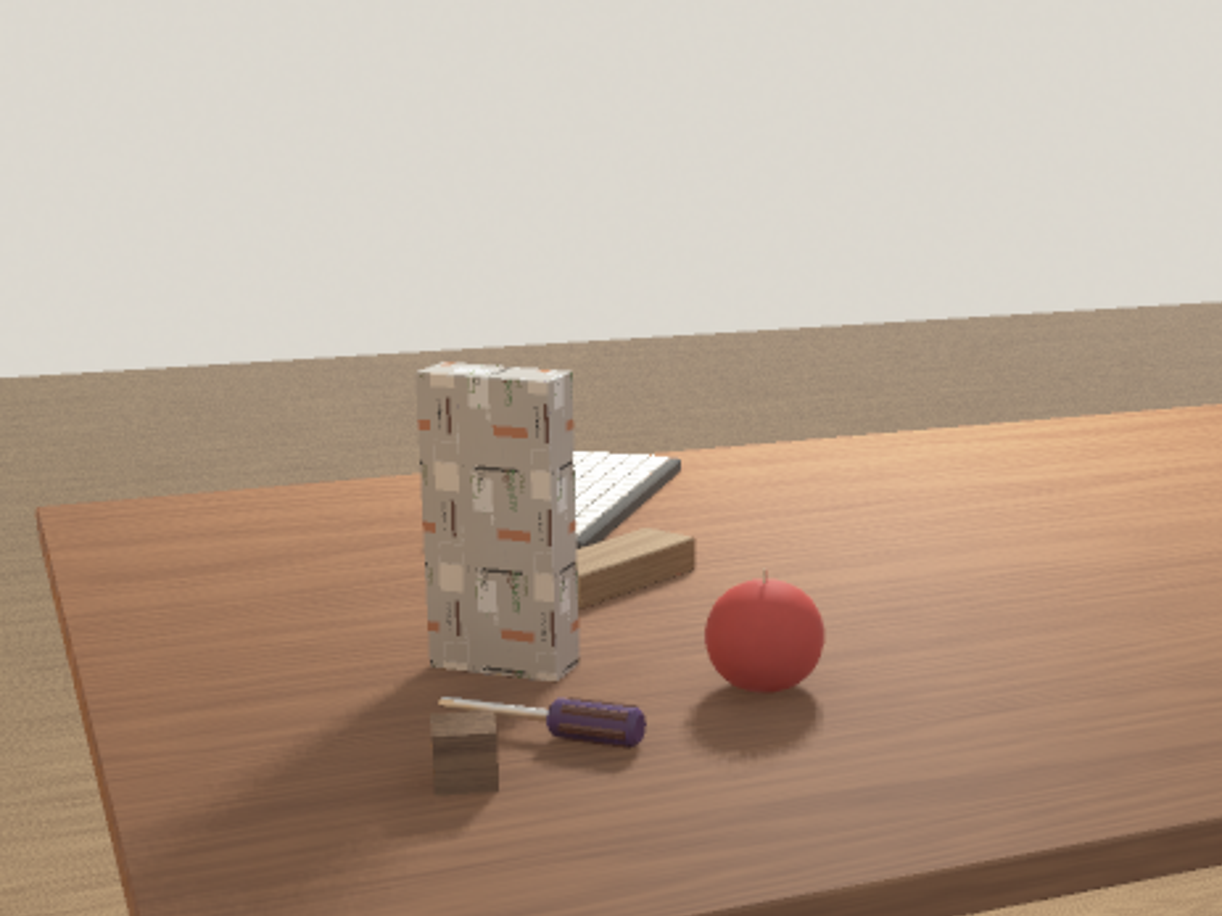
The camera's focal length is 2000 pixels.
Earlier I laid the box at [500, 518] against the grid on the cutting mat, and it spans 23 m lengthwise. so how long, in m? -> That 23 m doesn't fit this picture. I'd estimate 0.207 m.
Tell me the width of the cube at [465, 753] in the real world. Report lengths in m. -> ~0.035 m
